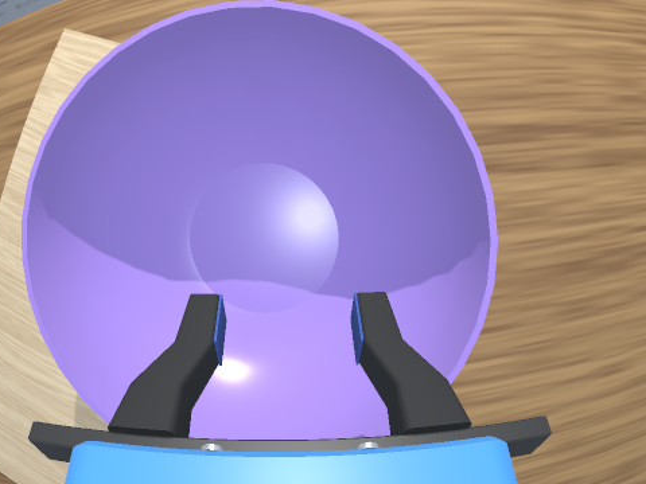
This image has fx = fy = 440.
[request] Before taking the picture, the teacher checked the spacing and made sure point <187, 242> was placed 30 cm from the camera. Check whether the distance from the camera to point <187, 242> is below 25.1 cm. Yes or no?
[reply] no
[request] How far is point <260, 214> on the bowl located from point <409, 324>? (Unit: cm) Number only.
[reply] 12.3
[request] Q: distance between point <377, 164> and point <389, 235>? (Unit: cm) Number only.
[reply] 4.7
